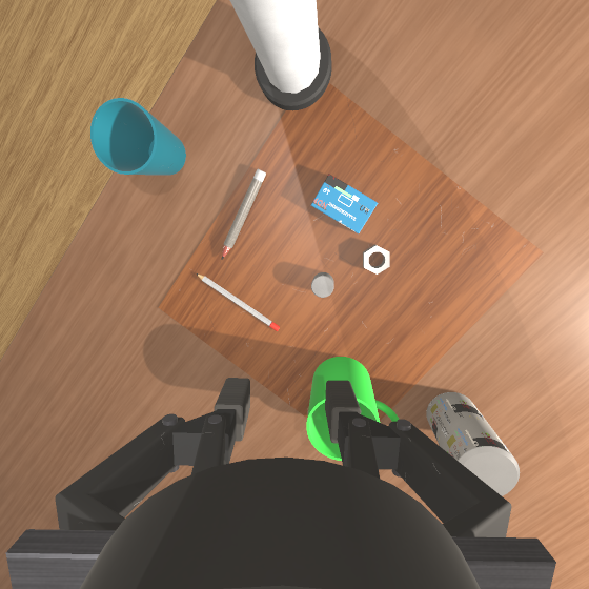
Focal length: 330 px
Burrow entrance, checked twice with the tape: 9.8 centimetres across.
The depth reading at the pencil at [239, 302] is 46.2 centimetres.
